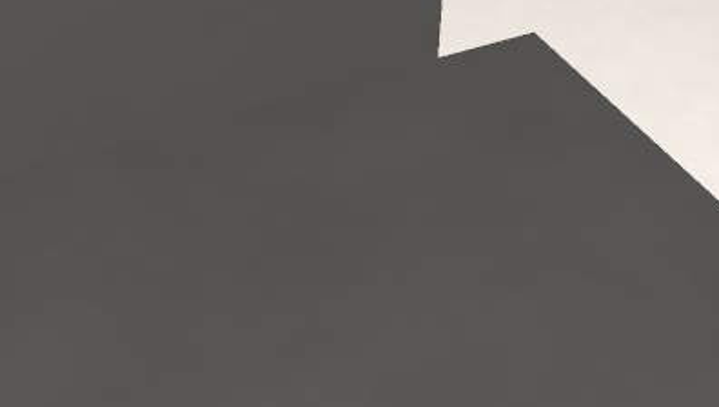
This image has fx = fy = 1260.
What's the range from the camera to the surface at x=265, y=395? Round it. around 39 centimetres
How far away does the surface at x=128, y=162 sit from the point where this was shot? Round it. around 47 centimetres
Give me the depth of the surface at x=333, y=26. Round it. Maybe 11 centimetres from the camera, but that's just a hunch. around 62 centimetres
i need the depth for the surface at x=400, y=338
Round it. around 41 centimetres
